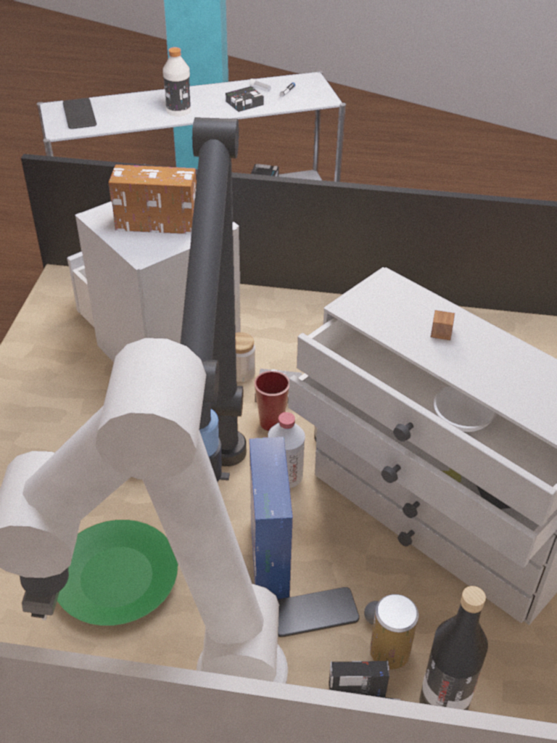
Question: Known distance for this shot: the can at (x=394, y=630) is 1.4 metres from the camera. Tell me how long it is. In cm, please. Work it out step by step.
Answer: Distance from the camera ≈ 140.0 cm (as stated)
Endpoints: (387, 660), (400, 595)
Span in pixels = √((400 - 387)² + (660 - 595)²) = 66 px
Focal length ≈ 900 px
True span = distance from the camera · span in pixels / focal length = 140.0 · 66 / 900 = 10.3 cm
